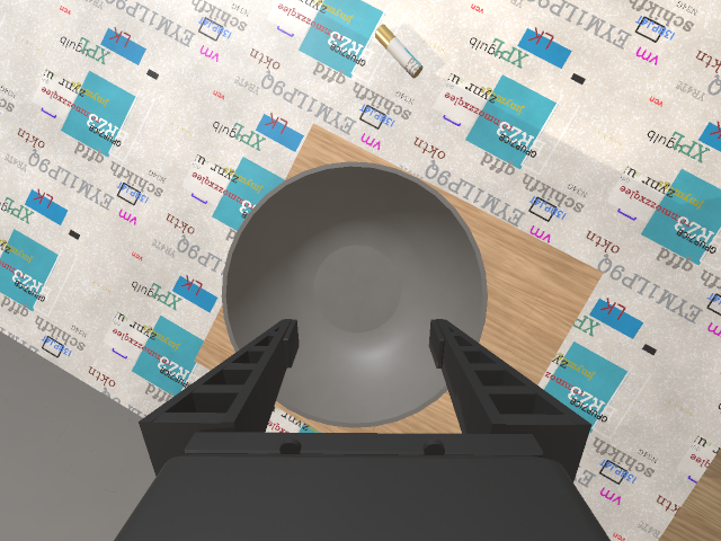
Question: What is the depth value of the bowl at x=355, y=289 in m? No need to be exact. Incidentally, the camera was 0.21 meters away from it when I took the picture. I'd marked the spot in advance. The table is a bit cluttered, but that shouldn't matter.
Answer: 0.21 meters

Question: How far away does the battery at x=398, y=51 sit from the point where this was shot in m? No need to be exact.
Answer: about 0.2 meters

